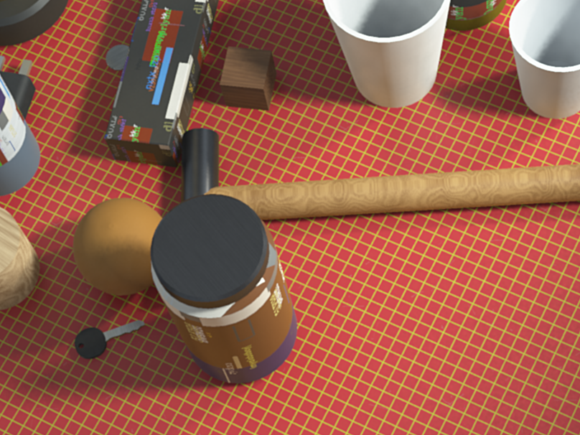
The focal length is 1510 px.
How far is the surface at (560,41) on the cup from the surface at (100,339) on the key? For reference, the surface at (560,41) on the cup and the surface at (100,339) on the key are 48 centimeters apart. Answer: 48 centimeters
